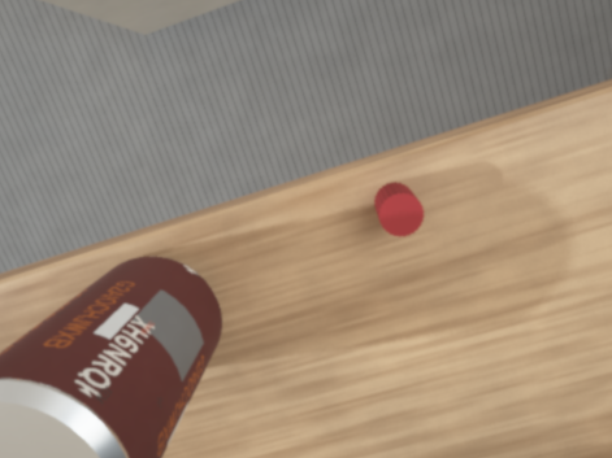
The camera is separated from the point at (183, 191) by 1082 mm.
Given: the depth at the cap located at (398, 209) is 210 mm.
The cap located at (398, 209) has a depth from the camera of 210 mm.
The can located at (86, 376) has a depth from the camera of 150 mm.
